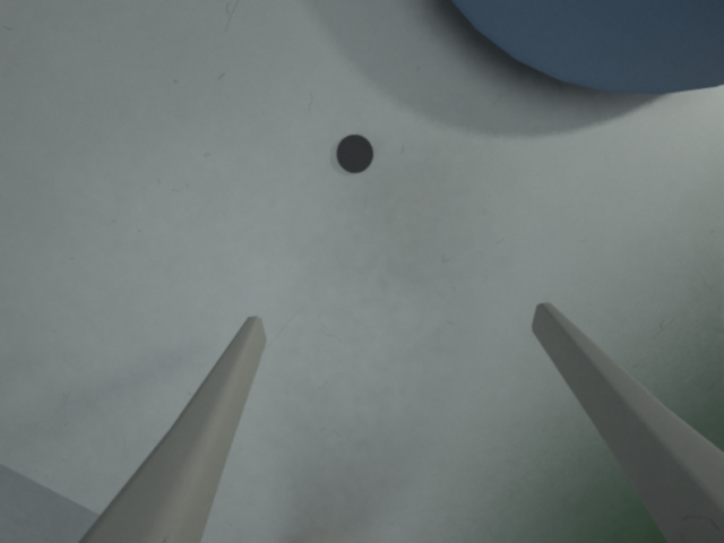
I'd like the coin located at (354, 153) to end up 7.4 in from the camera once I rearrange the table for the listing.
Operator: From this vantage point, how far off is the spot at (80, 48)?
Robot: It's 7.7 in away.
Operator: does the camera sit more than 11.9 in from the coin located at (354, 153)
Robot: No.
